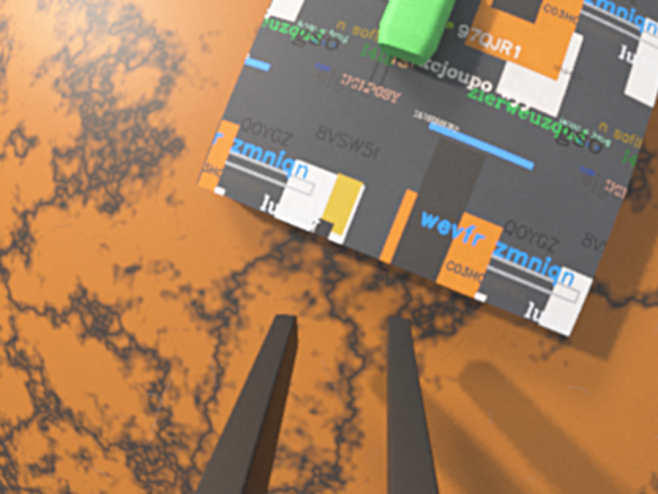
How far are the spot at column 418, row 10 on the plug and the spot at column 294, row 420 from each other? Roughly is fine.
about 6 inches
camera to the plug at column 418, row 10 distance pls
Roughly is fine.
about 6 inches
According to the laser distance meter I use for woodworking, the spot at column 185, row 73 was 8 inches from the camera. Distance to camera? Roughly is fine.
8 inches
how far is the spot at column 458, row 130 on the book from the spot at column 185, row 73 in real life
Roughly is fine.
about 4 inches
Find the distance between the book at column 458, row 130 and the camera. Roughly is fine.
about 7 inches
